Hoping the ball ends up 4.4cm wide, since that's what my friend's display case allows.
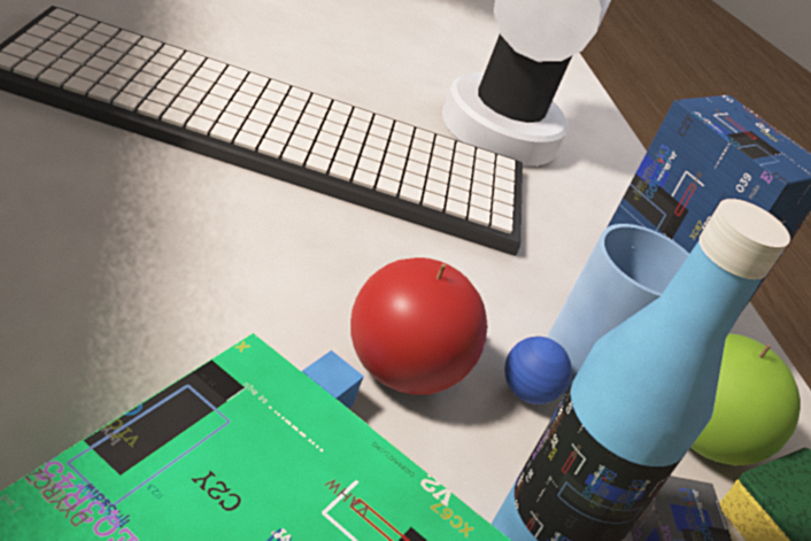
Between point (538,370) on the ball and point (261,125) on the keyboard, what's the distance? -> 30.4cm
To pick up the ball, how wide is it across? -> 4.1cm
